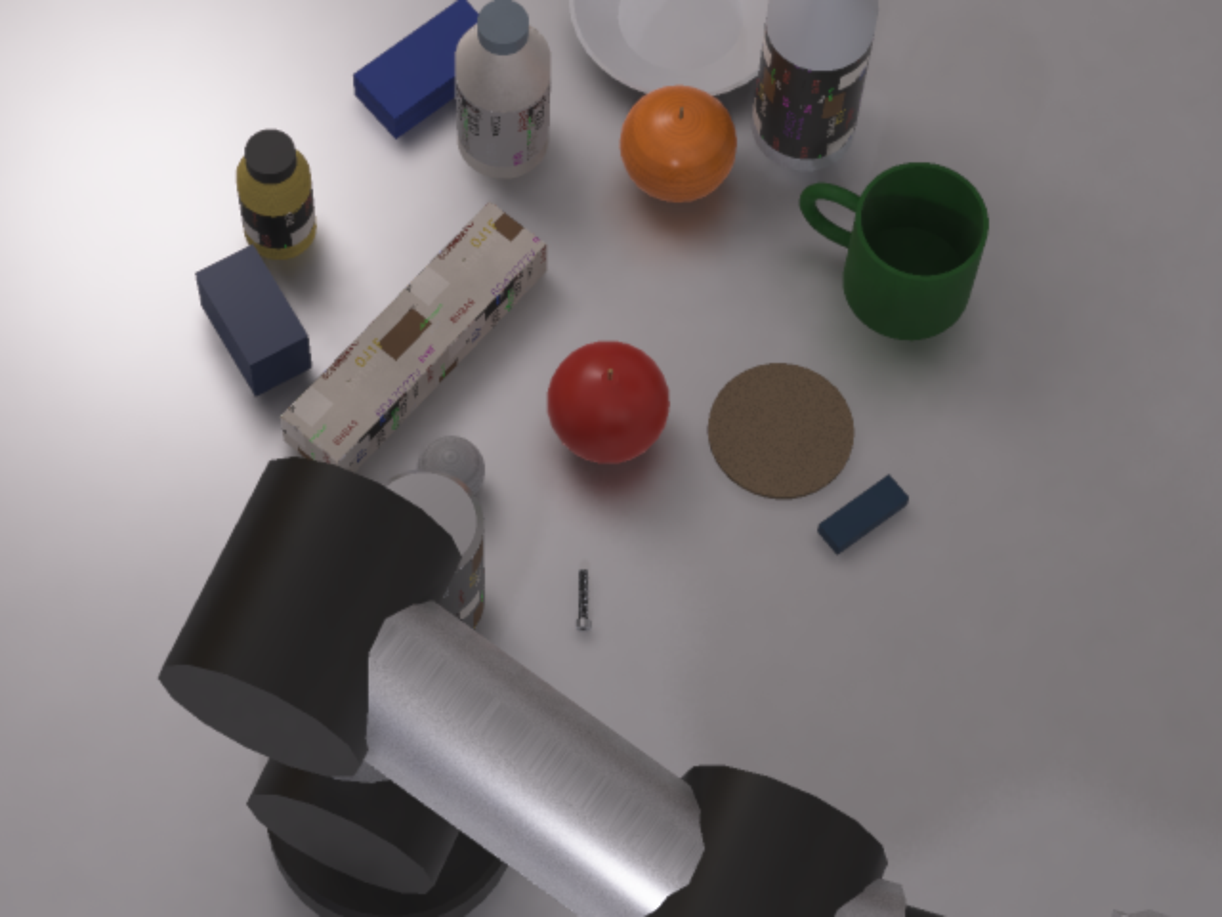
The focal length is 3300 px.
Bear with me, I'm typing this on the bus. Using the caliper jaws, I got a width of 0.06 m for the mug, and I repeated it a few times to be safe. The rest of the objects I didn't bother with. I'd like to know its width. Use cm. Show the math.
True size ~ 6.0 cm (your figure)
Answer: 6.0 cm
